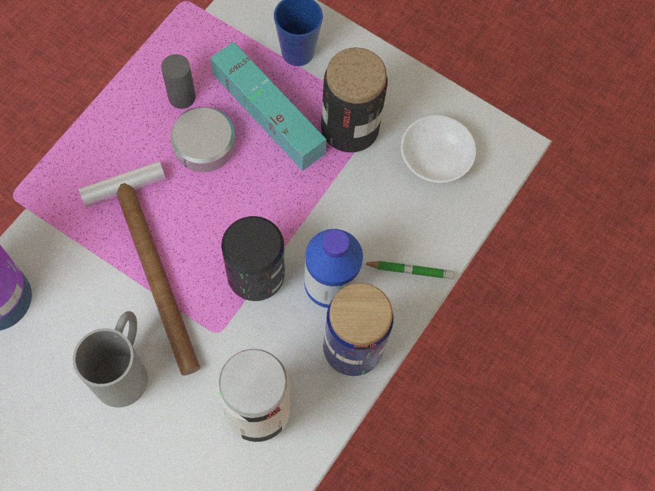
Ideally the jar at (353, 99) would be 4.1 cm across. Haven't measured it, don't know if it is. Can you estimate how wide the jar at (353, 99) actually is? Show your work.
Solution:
Distance ≈ 116.3 cm
Opposite edges: (322, 97), (383, 102)
Size in pixels = √((383 − 322)² + (102 − 97)²) = 61 px
Focal length ≈ 930 px
Physical size = distance × size in pixels ÷ focal length = 116.3 × 61 ÷ 930 = 7.6 cm
